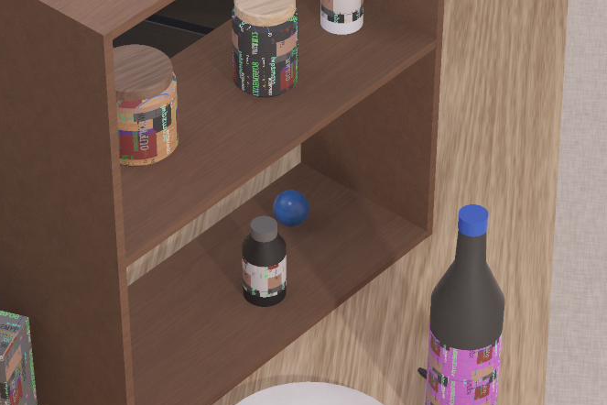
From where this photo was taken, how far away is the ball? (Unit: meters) Roughly 2.78 meters from the viewpoint.
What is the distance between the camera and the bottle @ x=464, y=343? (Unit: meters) That's 2.44 meters.
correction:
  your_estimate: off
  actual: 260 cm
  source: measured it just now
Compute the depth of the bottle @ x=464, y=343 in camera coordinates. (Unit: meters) 2.6 meters, as you mentioned.
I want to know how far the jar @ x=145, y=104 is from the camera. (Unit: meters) That's 2.56 meters.
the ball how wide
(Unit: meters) 0.04 meters
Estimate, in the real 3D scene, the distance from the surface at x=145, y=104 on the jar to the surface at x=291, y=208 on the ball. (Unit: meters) Straight line: 0.45 meters.
